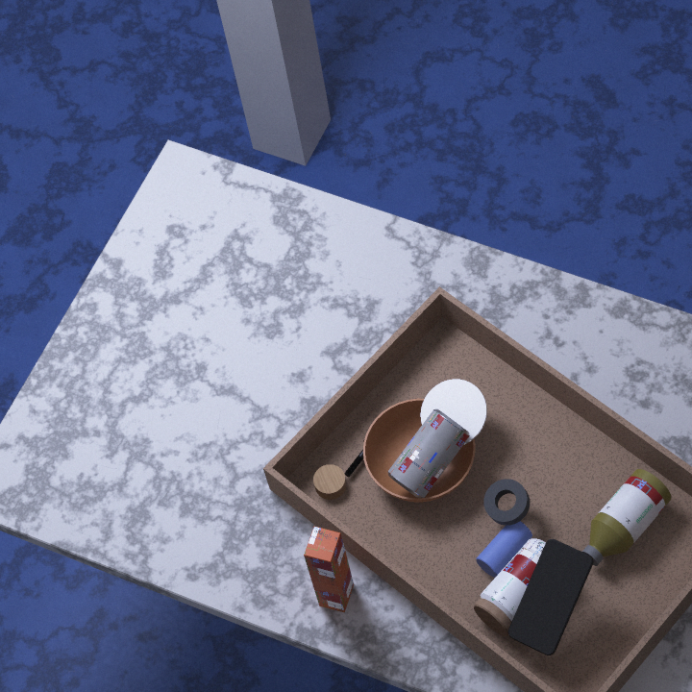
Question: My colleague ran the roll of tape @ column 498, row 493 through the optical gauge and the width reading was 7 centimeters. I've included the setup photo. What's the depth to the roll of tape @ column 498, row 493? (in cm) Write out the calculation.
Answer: True span ≈ 7.0 cm (your figure)
Endpoints: (490, 485), (522, 517)
Span in pixels = sqrt((522 - 490)^2 + (517 - 485)^2) = 45 px
Focal length ≈ 1850 px
Distance from the camera = focal length * true span / span in pixels = 1850 * 7.0 / 45 = 287.8 cm
